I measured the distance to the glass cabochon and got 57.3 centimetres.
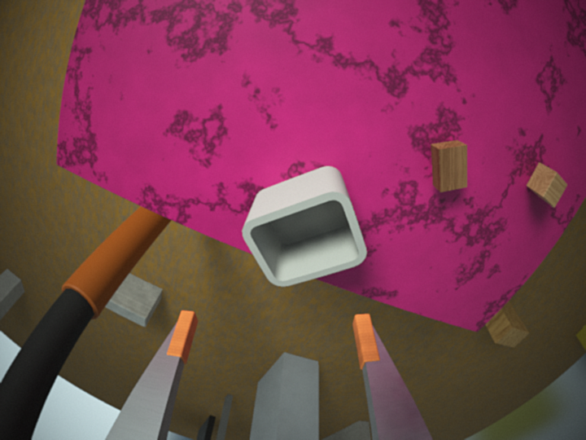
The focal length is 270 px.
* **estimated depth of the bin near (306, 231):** 30 centimetres
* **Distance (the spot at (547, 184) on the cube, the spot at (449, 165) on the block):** 14.5 centimetres
